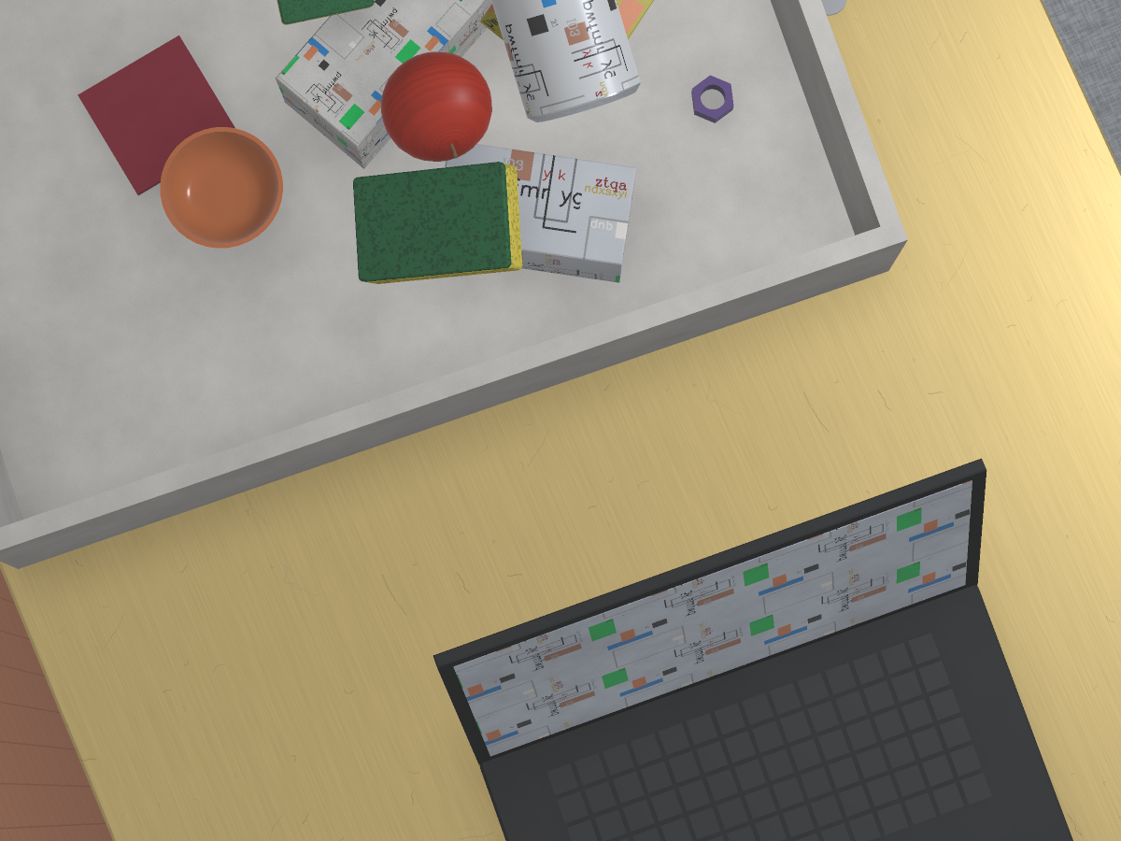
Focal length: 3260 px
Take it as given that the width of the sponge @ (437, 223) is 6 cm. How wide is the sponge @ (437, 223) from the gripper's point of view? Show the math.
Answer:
Physical size = 6.0 cm, as given
No estimate is needed, so the answer is 6.0 cm.
